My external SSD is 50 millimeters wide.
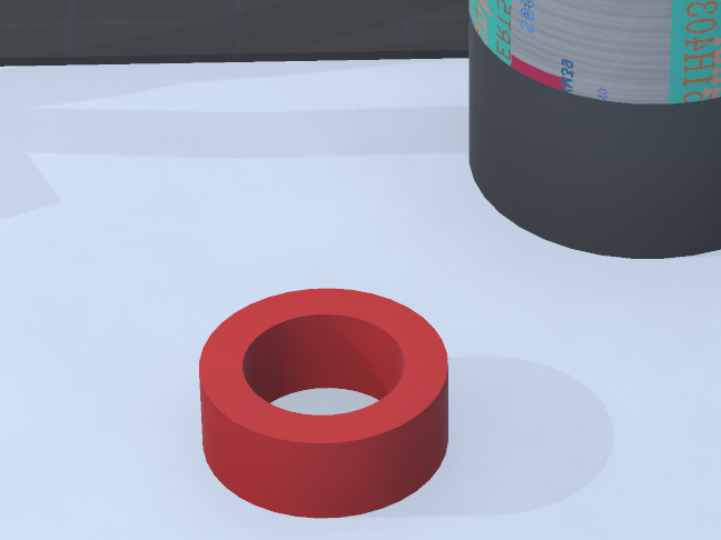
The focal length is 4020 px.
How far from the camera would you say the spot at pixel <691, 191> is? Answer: 840 millimeters
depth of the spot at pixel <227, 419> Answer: 780 millimeters
